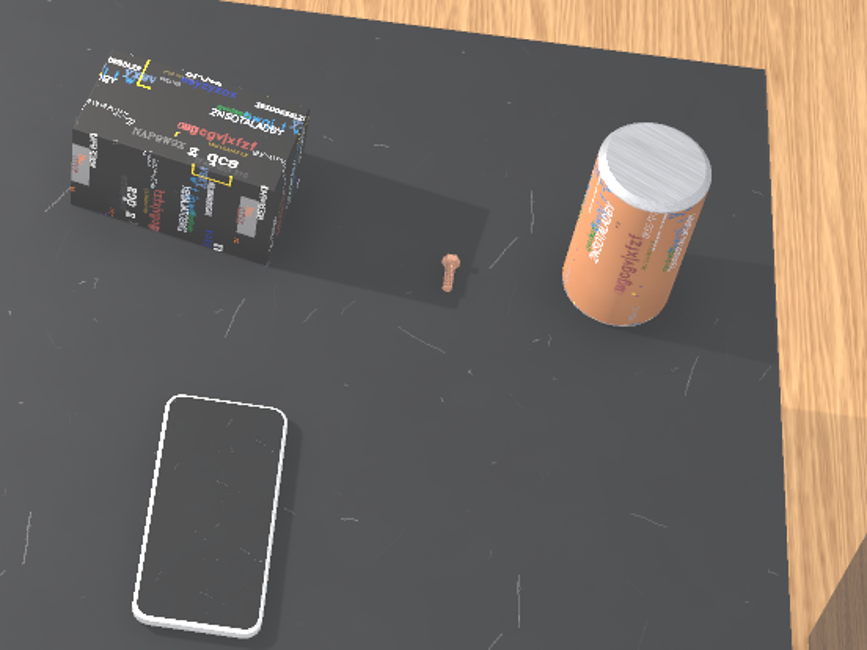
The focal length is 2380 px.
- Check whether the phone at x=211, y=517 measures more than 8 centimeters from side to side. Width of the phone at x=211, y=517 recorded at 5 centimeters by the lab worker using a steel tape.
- no
